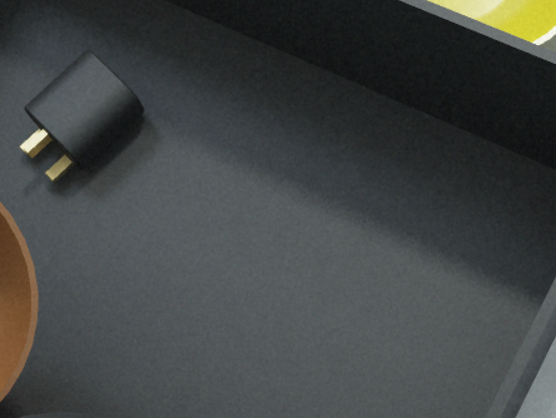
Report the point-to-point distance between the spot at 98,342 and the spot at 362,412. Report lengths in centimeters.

14 cm

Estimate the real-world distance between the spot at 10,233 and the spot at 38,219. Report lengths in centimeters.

11.1 cm

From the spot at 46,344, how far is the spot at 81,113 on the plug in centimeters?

12.1 cm

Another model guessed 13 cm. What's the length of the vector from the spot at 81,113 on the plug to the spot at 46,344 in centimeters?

12.1 cm

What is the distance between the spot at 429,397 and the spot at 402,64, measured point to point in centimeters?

16.2 cm

